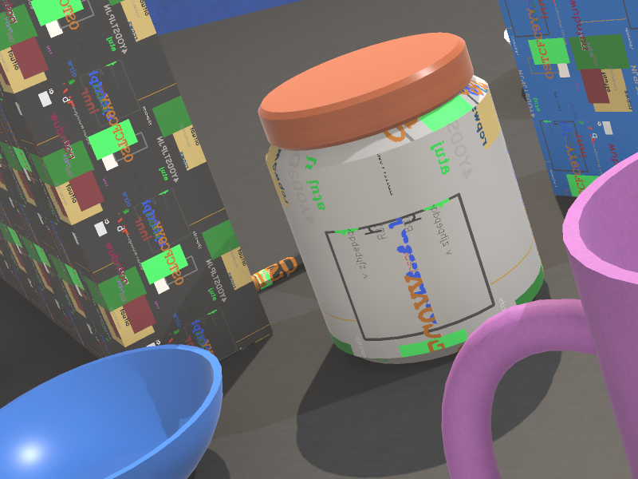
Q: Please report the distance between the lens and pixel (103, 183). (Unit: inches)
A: 18.7 in
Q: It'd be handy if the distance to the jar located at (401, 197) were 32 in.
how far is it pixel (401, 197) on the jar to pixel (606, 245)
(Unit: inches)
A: 7.3 in
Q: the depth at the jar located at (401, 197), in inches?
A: 16.5 in
